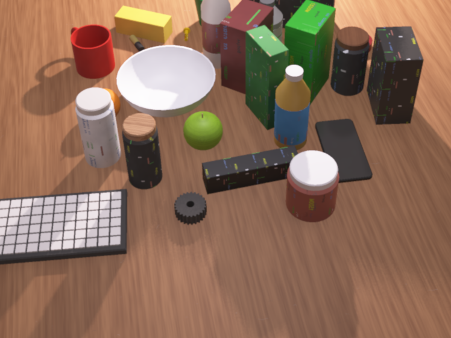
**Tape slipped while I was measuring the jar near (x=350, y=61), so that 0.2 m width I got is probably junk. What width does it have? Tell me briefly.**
The jar near (x=350, y=61) has a width of 0.06 m.

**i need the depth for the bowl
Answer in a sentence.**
The distance from the camera to the bowl is 1.52 m.

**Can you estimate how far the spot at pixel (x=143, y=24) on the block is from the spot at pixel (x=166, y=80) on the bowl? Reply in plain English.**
Straight-line distance, the spot at pixel (x=166, y=80) on the bowl to the spot at pixel (x=143, y=24) on the block: 0.16 m.

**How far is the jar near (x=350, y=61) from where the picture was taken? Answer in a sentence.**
The distance from the camera to the jar near (x=350, y=61) is 1.41 m.

